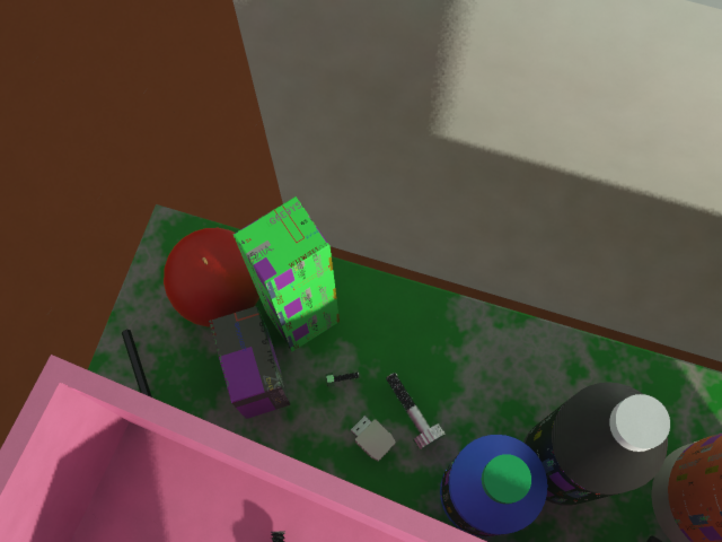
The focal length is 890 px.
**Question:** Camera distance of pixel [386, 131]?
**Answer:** roughly 39.2 inches

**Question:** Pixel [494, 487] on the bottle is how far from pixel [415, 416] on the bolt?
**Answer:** roughly 5.4 inches

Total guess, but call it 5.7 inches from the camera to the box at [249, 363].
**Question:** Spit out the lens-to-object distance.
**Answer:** roughly 25.2 inches

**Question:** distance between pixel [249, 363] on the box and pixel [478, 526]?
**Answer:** roughly 7.7 inches

